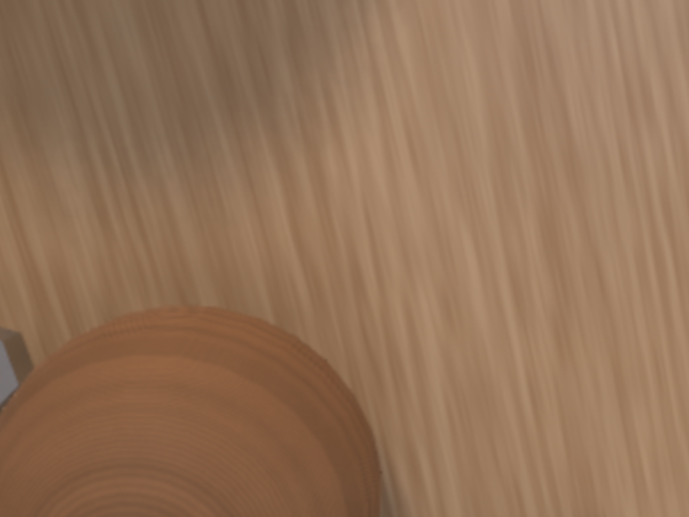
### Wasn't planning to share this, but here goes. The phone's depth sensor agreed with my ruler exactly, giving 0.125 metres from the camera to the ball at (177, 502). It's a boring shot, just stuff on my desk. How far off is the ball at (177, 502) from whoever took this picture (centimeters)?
12.5

